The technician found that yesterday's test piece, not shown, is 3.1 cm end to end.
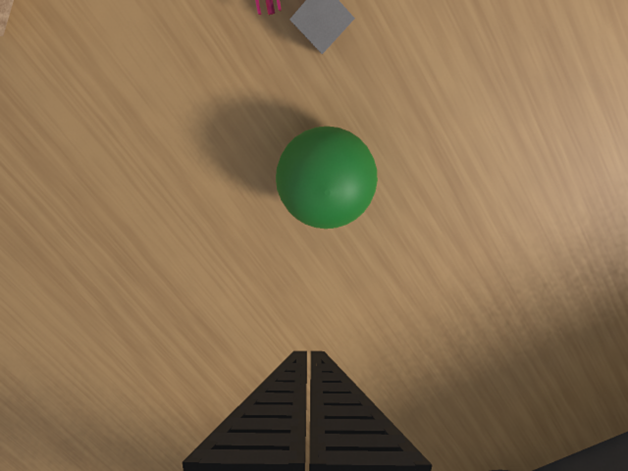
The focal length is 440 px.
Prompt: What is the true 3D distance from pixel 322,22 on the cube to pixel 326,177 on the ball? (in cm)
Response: 9.5 cm

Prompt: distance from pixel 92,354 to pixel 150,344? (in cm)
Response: 5.5 cm

